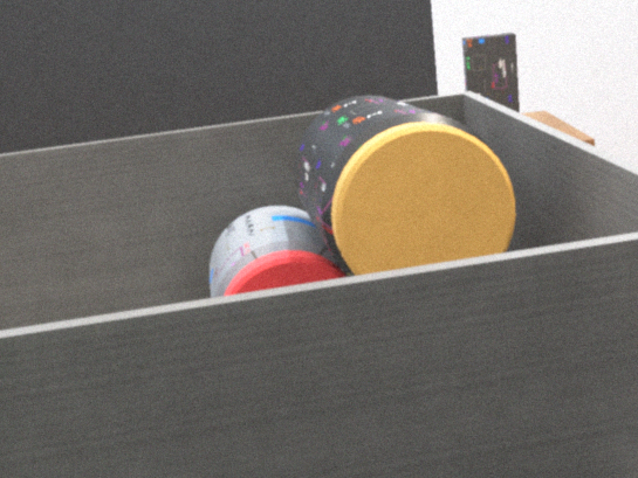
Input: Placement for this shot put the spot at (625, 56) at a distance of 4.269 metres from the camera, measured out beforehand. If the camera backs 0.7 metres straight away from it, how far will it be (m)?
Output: 4.969 metres
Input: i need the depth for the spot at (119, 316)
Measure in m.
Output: 0.326 metres
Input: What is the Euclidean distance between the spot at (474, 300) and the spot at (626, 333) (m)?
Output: 0.062 metres
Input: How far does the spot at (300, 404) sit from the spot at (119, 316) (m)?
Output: 0.072 metres
